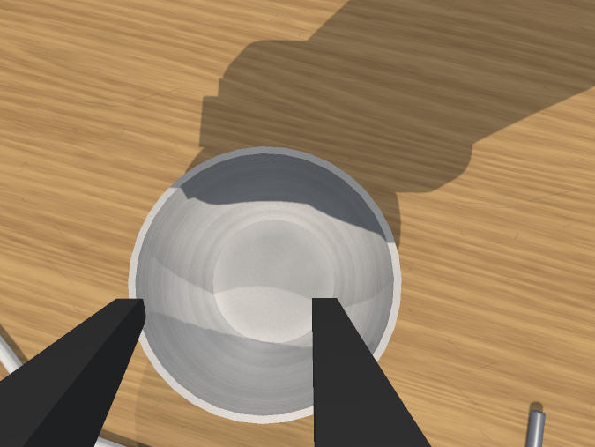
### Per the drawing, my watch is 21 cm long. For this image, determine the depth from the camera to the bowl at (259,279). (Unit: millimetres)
223 mm.

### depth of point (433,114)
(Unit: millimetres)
231 mm.

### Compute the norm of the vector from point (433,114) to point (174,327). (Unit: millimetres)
160 mm.

